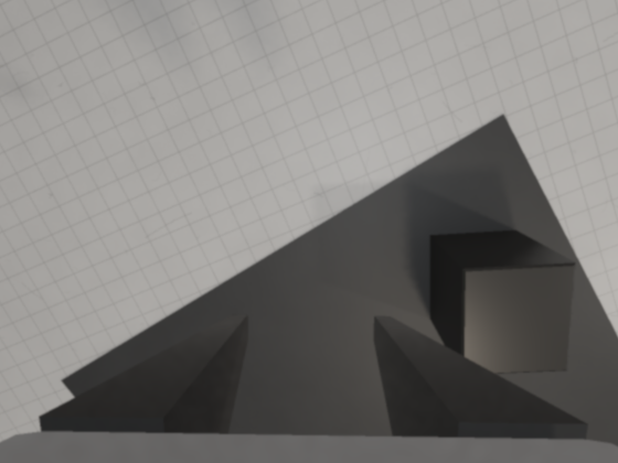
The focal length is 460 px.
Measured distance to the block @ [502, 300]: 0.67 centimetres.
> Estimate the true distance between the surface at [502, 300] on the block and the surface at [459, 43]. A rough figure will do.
14 centimetres.
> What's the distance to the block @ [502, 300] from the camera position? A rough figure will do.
About 21 centimetres, going by the photo. Is 0.67 centimetres a typo?
